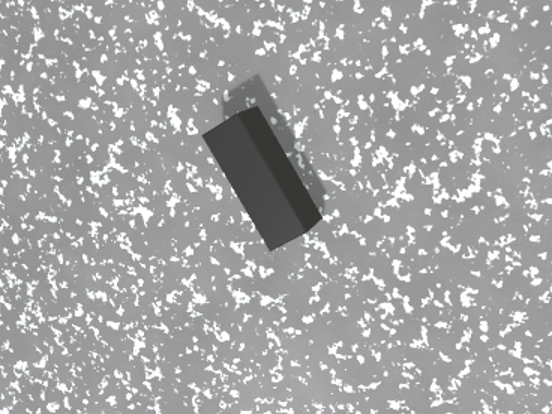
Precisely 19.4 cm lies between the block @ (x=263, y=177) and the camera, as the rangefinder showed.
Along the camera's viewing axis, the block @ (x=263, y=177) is 19.4 cm out.
